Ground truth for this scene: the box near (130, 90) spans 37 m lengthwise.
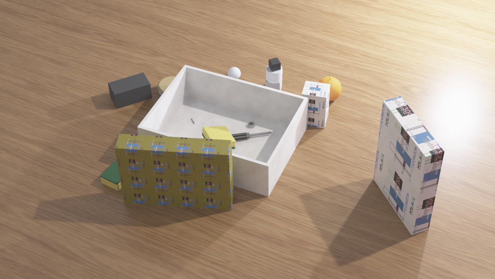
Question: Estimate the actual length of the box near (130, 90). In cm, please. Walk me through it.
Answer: 37 m can't be right, so I'll go by the picture.
Distance ≈ 261.0 cm
Edge pixels: (110, 96), (150, 84)
Apparent span = √((150 − 110)² + (96 − 84)²) = 42 px
Focal length ≈ 850 px
Actual span = distance × apparent span / focal length = 261.0 × 42 / 850 = 12.9 cm
